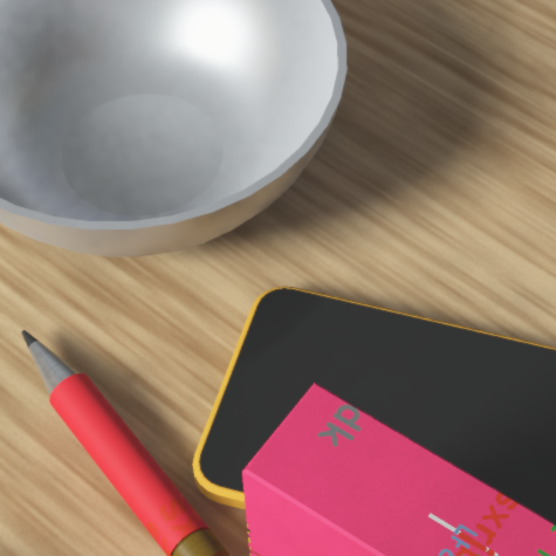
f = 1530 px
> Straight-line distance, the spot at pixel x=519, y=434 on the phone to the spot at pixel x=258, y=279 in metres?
0.103 m
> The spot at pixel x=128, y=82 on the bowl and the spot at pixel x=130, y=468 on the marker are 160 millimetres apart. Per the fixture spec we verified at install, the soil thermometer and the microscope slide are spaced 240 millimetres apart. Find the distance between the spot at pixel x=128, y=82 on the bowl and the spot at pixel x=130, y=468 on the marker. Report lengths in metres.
0.16 m
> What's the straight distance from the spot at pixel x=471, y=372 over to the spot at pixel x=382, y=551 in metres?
0.129 m
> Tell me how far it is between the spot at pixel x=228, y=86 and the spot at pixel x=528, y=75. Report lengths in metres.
0.108 m
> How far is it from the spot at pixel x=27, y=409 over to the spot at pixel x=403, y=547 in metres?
0.165 m
